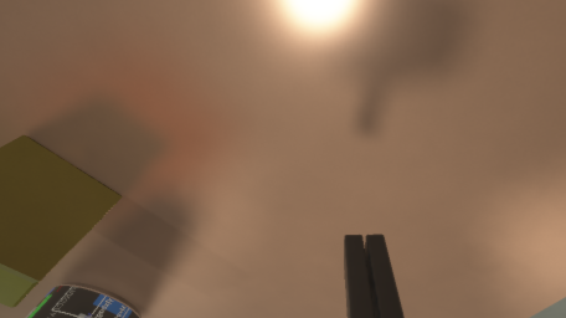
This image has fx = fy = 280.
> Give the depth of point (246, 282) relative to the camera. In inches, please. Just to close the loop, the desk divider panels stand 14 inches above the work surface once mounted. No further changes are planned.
7.5 inches
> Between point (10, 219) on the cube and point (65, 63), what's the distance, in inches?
2.6 inches
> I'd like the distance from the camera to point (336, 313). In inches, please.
7.5 inches
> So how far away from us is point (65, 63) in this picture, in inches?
4.5 inches
